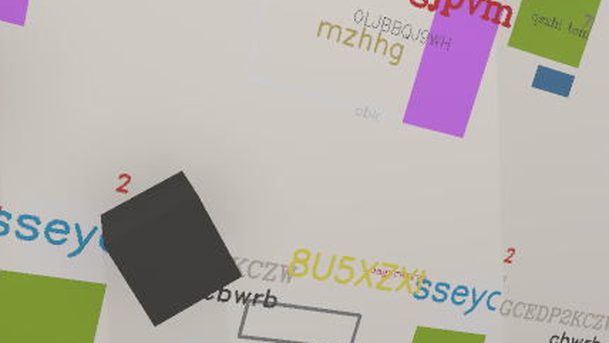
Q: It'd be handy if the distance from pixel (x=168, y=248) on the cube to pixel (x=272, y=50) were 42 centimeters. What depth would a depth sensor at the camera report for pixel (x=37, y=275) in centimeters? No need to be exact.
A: The depth is 27 centimeters.
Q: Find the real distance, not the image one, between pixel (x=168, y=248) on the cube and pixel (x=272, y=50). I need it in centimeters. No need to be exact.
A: It comes to 10 centimeters.
